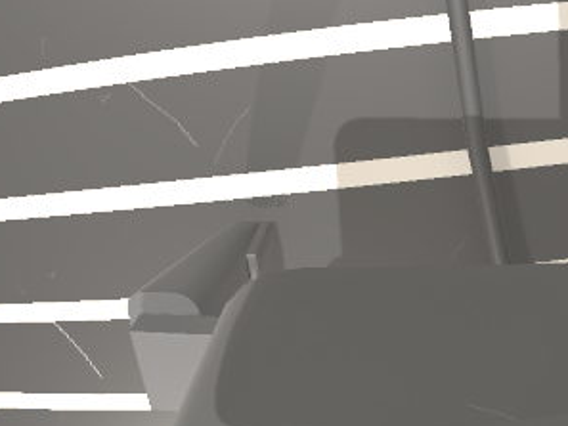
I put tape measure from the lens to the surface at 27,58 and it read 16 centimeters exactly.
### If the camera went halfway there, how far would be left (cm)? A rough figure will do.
8 centimeters

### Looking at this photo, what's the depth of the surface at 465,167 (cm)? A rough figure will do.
15 centimeters

